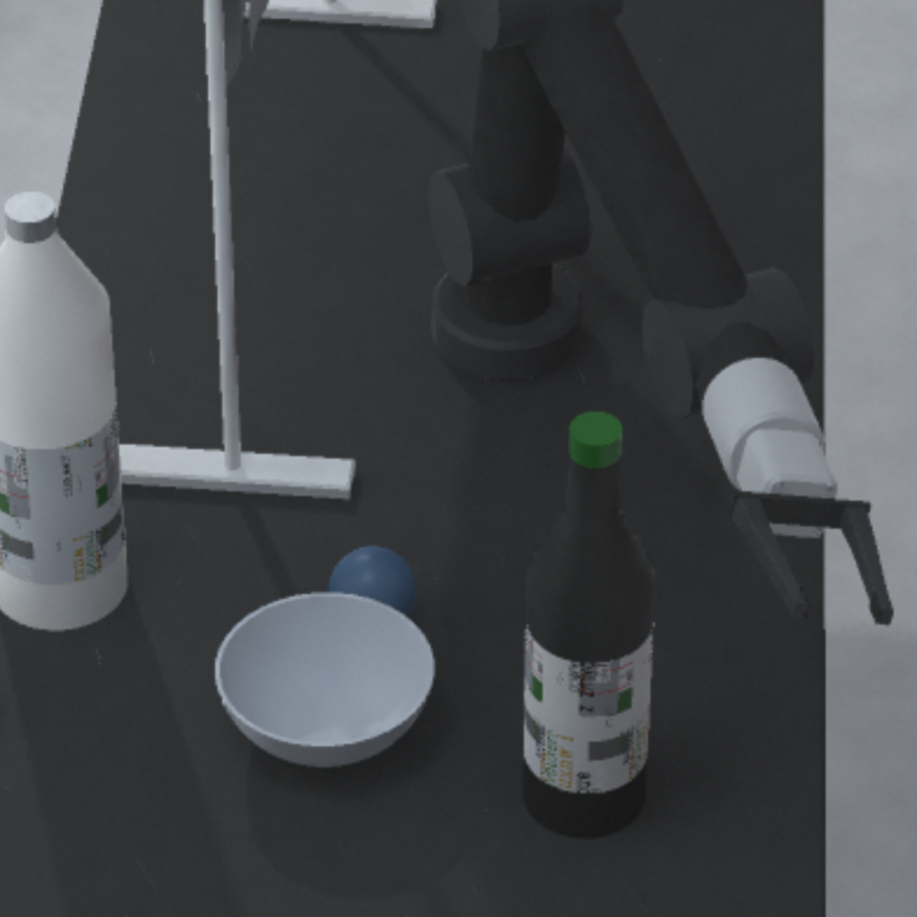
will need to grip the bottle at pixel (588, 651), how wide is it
Somewhere near 0.07 m.
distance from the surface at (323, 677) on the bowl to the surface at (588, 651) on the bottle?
Roughly 0.26 m.
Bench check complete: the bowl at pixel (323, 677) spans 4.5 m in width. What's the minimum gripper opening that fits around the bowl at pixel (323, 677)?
It looks closer to 0.13 m, so I'd double-check that 4.5 m.
